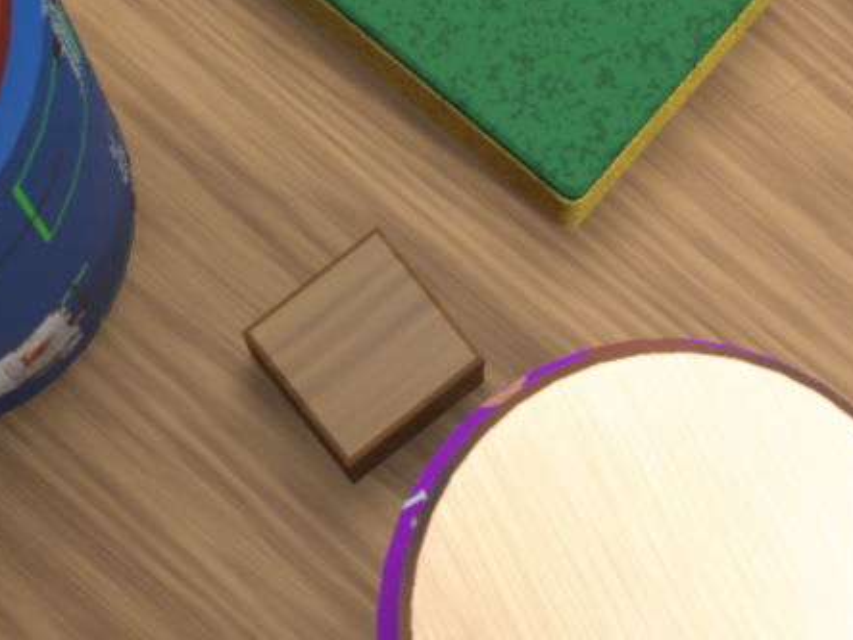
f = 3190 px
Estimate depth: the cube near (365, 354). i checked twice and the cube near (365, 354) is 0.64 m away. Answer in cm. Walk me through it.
Depth = 64.0 cm (from the question)
There's nothing to calculate: the depth is 64.0 cm.
